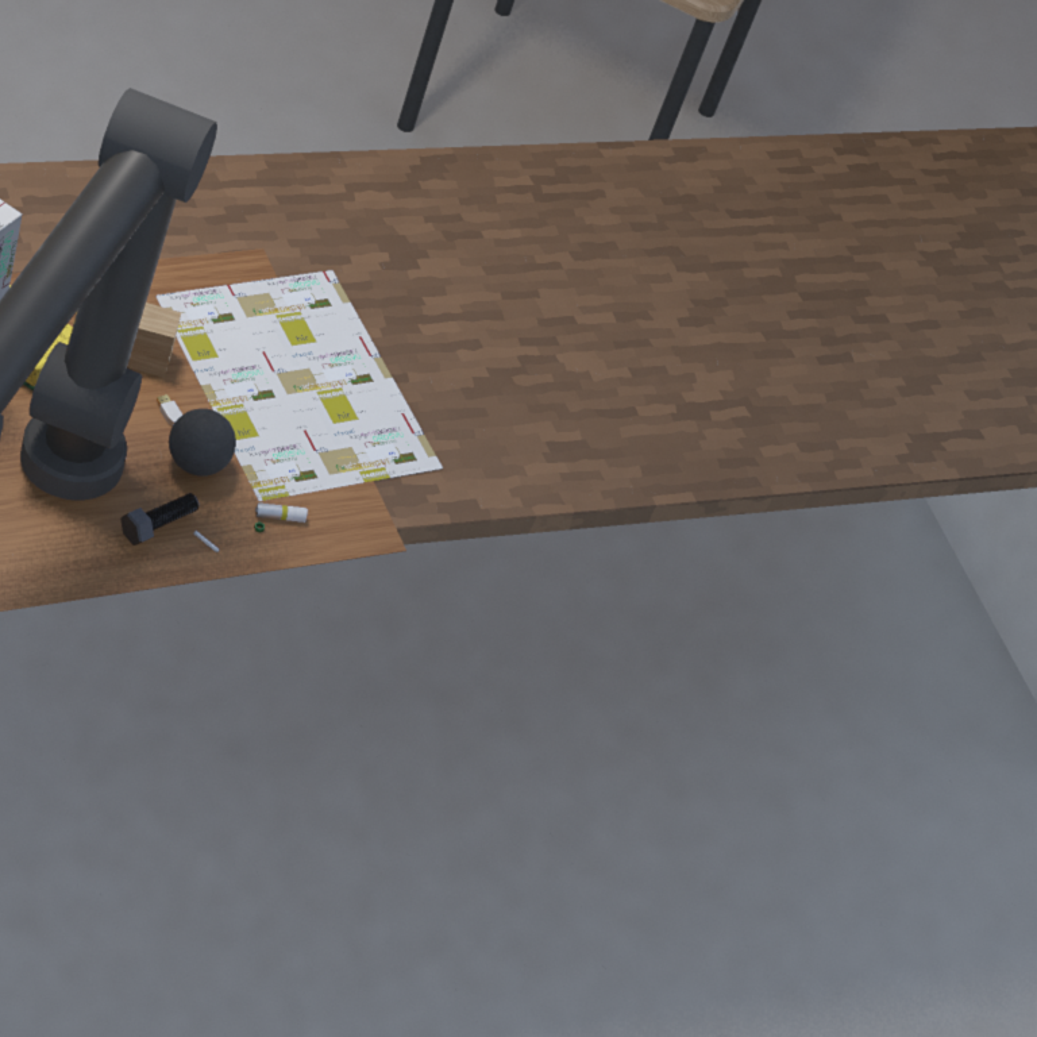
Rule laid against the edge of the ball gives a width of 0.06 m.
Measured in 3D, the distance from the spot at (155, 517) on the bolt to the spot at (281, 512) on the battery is 0.12 m.
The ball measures 0.06 m across.
